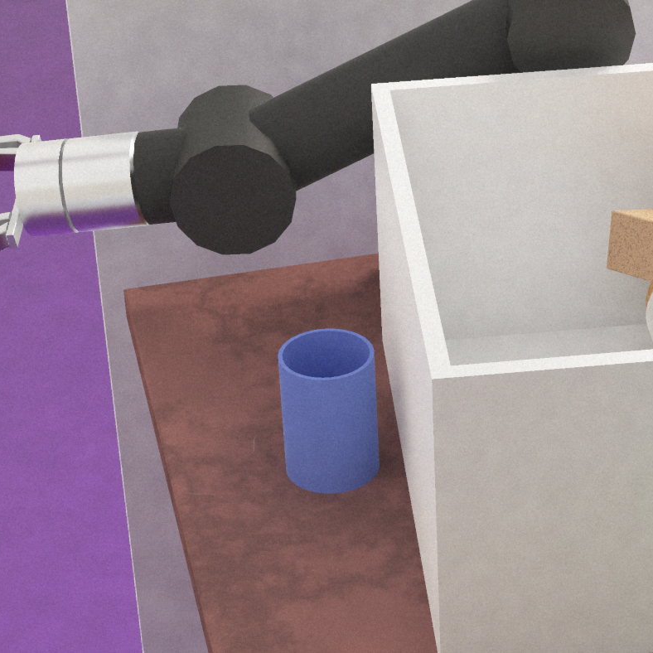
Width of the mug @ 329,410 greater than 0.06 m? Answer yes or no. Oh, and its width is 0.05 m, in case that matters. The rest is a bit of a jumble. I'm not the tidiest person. No.
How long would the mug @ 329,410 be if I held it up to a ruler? Roughly 0.09 m.
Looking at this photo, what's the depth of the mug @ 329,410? Roughly 1.21 m.
